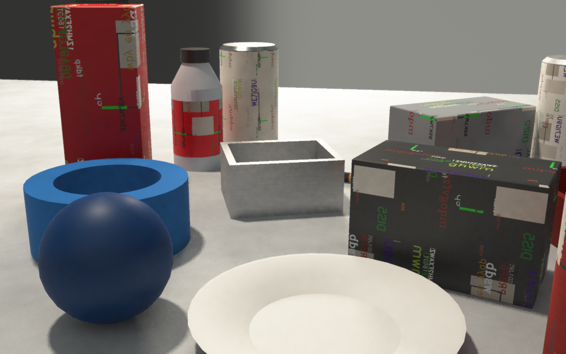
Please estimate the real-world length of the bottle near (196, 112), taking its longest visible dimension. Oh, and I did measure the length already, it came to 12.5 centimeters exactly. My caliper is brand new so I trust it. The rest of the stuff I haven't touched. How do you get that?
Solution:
Physical size = 12.5 cm (as stated)
Answer: 12.5 cm
